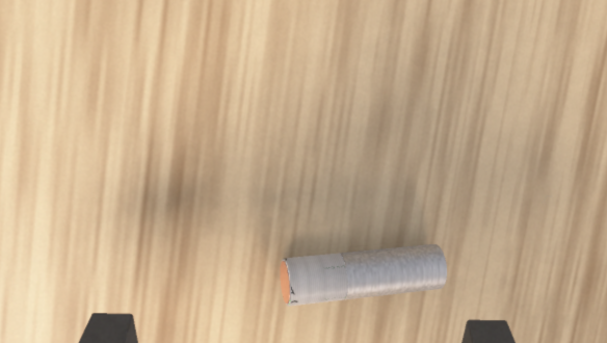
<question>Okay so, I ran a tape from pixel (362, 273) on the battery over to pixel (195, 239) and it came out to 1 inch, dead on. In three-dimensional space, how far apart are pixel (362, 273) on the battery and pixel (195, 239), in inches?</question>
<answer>I get 1 inch.</answer>
